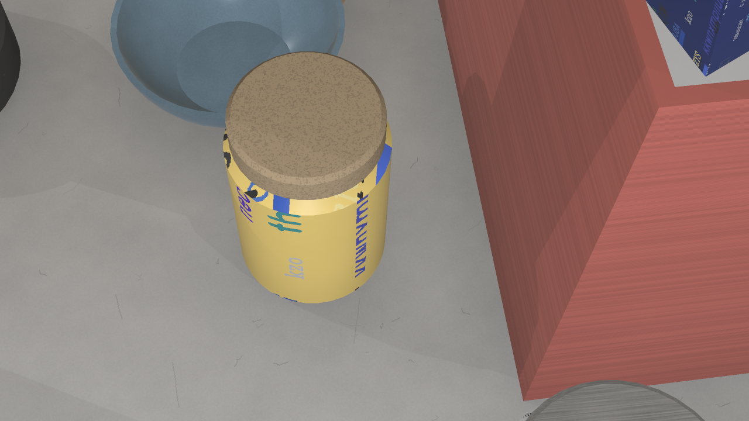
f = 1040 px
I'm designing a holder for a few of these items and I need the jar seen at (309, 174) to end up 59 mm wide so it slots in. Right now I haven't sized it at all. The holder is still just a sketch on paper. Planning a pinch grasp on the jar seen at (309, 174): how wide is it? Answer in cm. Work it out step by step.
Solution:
Depth: about 39.9 cm
Opposite edges: (227, 177), (389, 177)
Apparent size = 389 - 227 = 162 px
Physical size = depth * apparent size / focal length = 39.9 * 162 / 1040 = 6.2 cm
